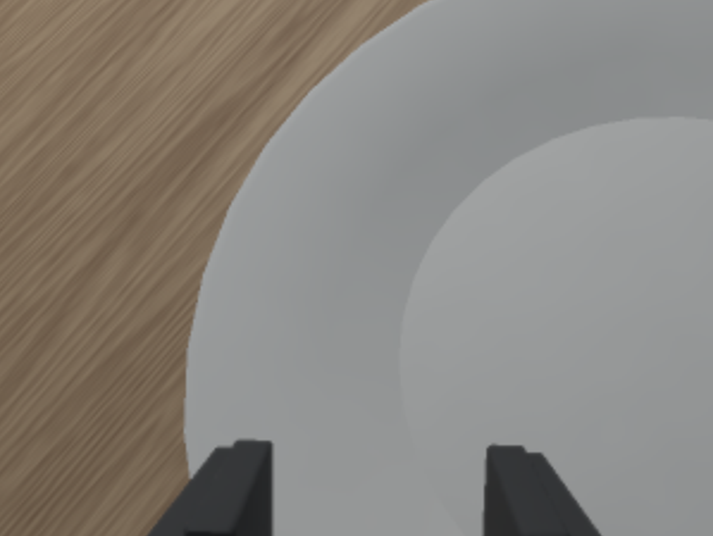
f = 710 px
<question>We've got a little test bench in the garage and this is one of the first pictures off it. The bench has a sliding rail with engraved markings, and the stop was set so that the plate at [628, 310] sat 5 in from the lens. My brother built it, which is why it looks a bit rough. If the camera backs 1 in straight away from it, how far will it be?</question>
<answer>6 in</answer>
